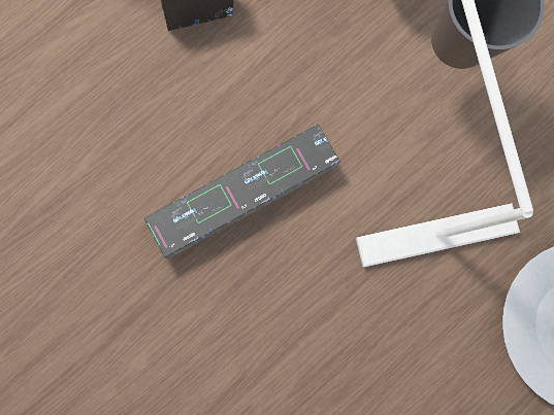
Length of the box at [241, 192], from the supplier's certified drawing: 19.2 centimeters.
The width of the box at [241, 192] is 4.4 centimeters.
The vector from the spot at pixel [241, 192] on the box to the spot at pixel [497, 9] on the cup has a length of 27.8 centimeters.
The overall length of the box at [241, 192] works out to 19.2 centimeters.
